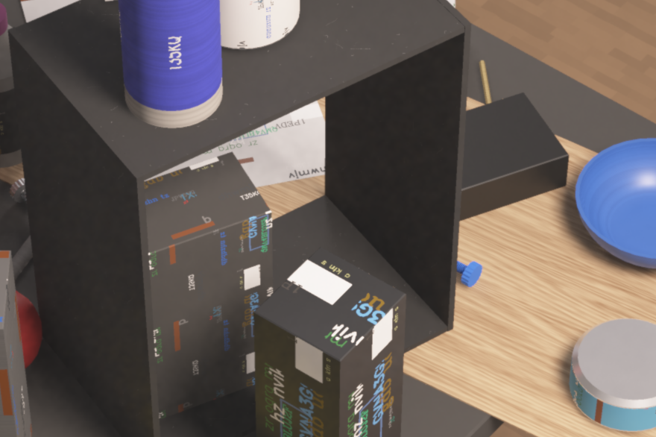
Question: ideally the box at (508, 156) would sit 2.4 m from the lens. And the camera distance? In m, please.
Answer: The z-distance from the camera to the box at (508, 156) is 2.09 m.

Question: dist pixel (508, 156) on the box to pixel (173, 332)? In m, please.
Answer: The segment joining pixel (508, 156) on the box and pixel (173, 332) has a length of 0.34 m.

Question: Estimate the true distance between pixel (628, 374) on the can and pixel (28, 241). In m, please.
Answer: The straight-line distance between pixel (628, 374) on the can and pixel (28, 241) is 0.47 m.

